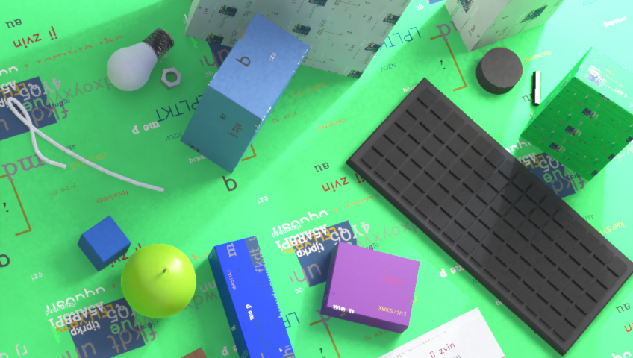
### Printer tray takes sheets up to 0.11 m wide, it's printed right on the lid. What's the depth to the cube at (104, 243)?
2.25 m.

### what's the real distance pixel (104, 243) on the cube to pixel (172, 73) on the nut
0.21 m.

